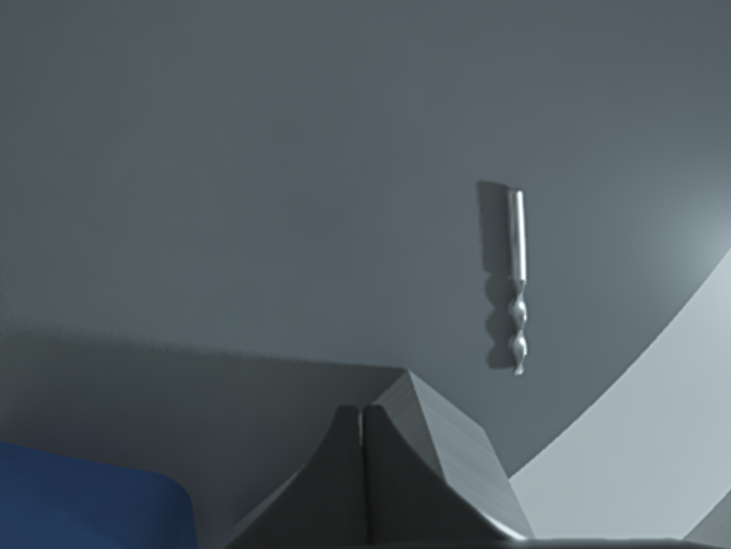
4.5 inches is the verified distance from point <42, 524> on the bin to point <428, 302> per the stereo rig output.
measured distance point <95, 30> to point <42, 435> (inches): 4.4
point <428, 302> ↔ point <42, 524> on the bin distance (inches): 4.5
